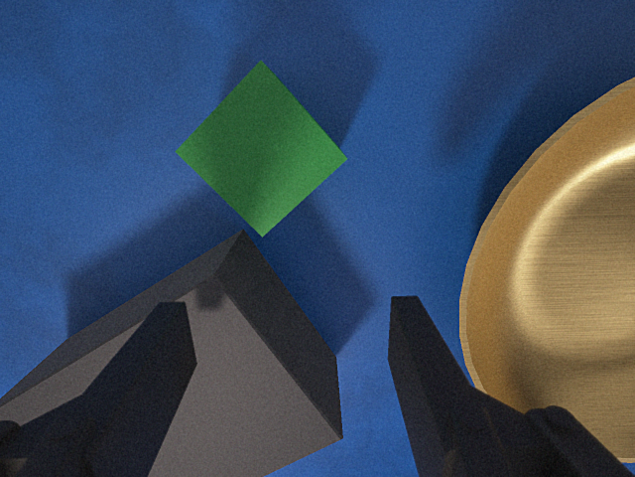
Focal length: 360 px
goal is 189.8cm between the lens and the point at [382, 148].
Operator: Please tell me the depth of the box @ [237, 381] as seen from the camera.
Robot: approximately 13.5cm
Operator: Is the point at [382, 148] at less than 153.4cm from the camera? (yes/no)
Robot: yes
